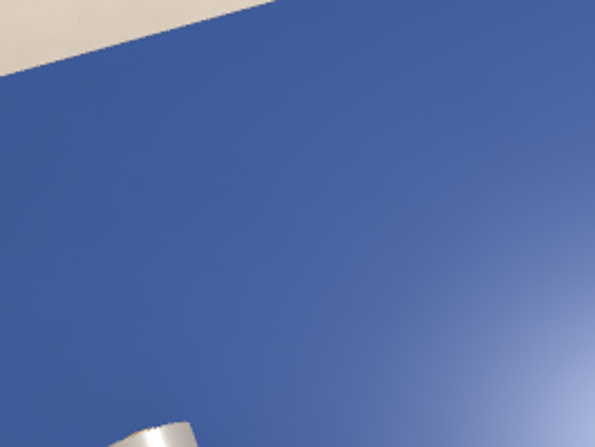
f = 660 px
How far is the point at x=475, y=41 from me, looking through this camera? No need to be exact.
7 in

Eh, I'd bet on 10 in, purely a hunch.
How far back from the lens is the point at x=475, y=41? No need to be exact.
7 in

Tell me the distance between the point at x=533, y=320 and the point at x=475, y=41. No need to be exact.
3 in

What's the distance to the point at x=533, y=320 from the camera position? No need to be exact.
6 in

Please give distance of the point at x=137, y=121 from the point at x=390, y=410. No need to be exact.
4 in

